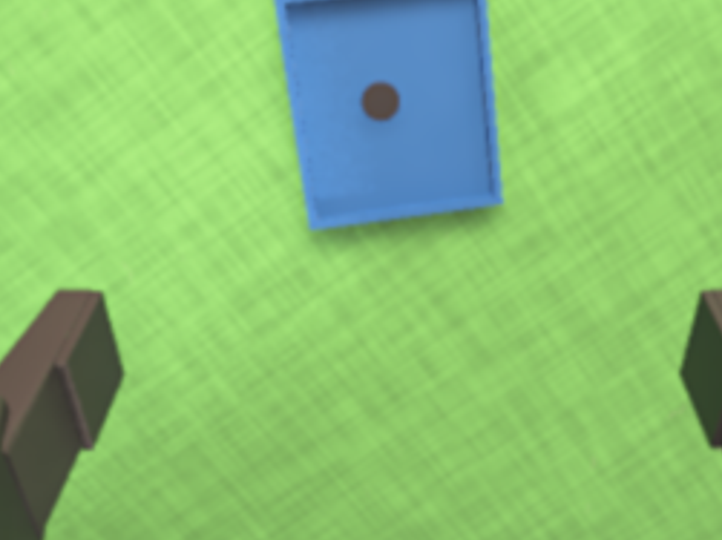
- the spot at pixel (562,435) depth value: 45.9 centimetres
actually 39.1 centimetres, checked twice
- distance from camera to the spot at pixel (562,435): 39.1 centimetres
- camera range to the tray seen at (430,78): 33.4 centimetres
